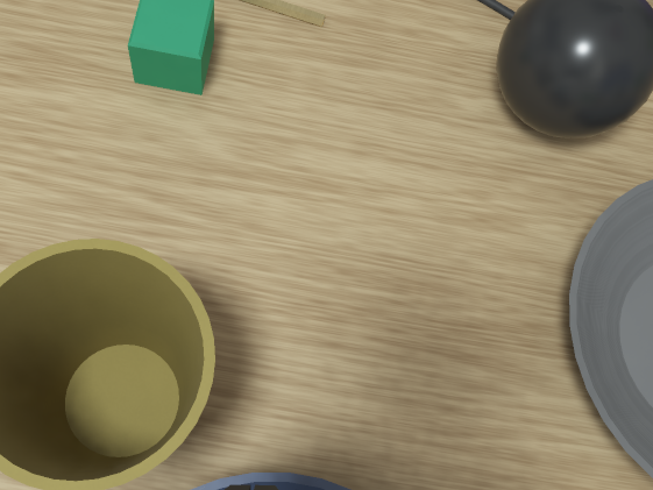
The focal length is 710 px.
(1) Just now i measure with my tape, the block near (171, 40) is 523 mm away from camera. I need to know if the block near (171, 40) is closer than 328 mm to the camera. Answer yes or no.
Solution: No
